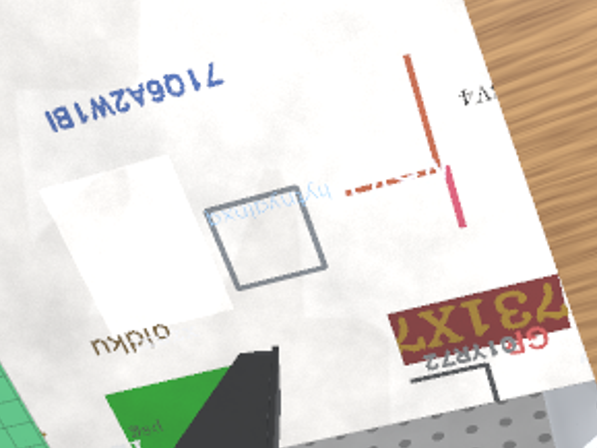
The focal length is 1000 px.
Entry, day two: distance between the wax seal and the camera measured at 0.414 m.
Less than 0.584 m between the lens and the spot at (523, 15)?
yes
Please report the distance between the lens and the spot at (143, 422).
0.524 m
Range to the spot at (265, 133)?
0.441 m
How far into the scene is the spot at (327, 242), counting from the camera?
0.465 m
